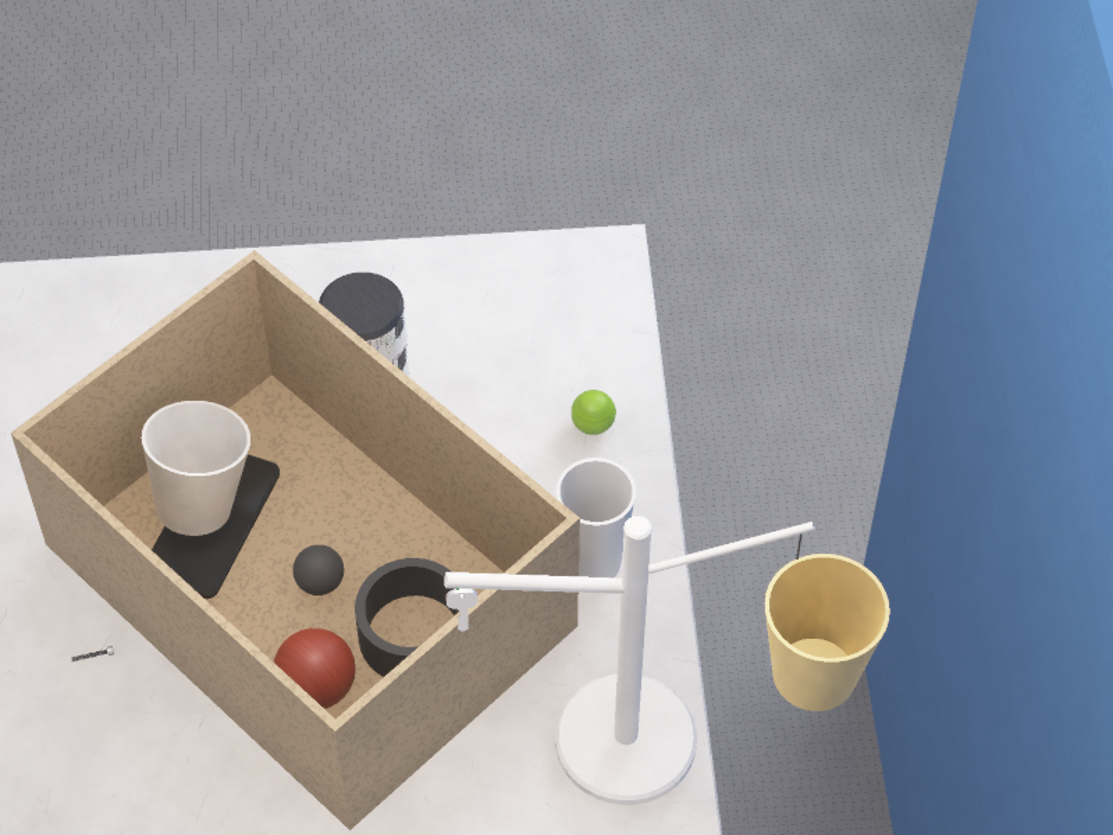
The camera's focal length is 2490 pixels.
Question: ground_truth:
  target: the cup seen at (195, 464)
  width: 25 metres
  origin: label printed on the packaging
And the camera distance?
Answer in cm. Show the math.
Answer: 25 metres can't be right, so I'll go by the picture.
Actual size ≈ 7.7 cm
Edge pixels: (148, 468), (242, 468)
Size in pixels = 242 − 148 = 94 px
Distance from the camera = focal length × actual size / size in pixels = 2490 × 7.7 / 94 = 204.0 cm
